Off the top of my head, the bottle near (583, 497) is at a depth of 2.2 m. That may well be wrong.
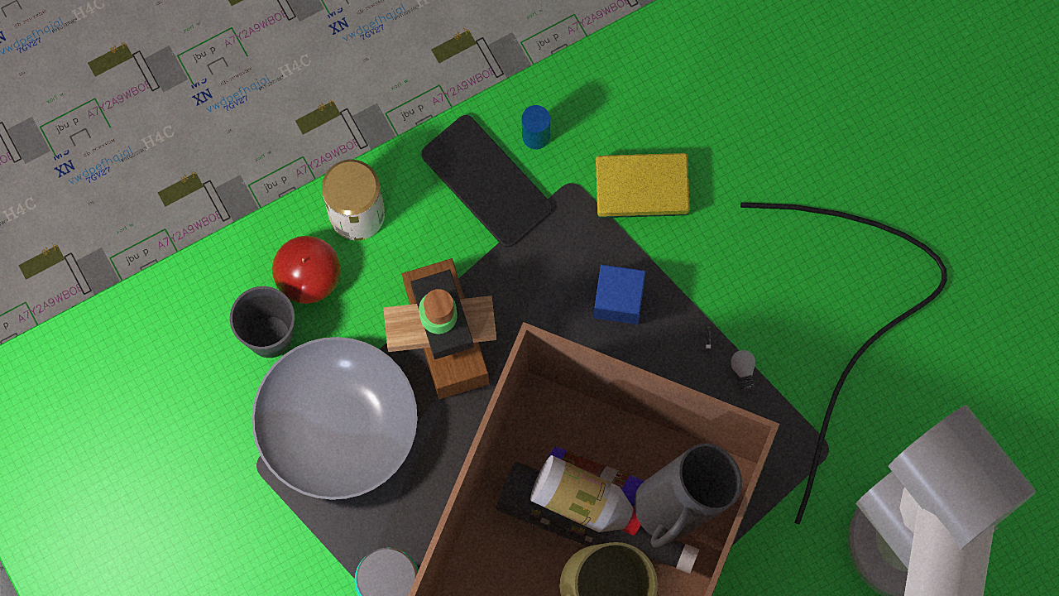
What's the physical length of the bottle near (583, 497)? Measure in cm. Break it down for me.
Depth ≈ 329.4 cm
Edges: (537, 476), (639, 523)
Size in pixels = √((639 - 537)² + (523 - 476)²) = 112 px
Focal length ≈ 3010 px
Real size = depth × size in pixels / focal length = 329.4 × 112 / 3010 = 12.3 cm
